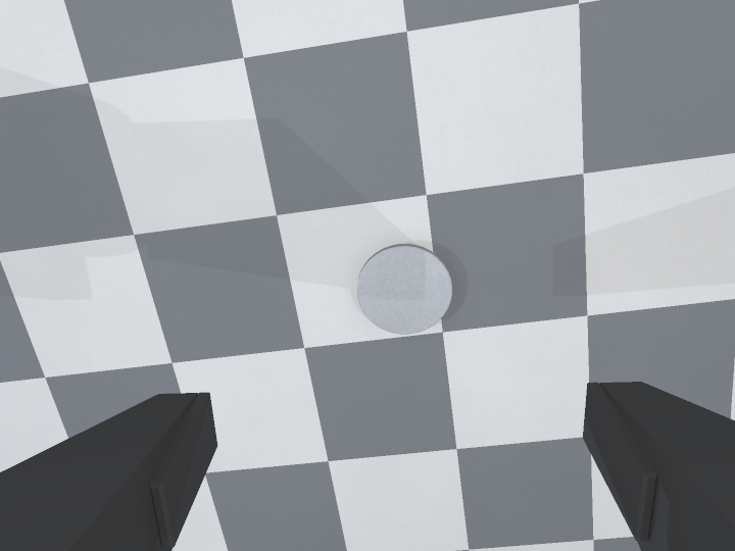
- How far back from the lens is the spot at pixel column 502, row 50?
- 11.5 centimeters
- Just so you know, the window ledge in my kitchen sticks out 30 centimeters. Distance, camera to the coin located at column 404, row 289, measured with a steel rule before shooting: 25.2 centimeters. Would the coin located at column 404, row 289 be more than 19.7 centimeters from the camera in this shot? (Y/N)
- Y
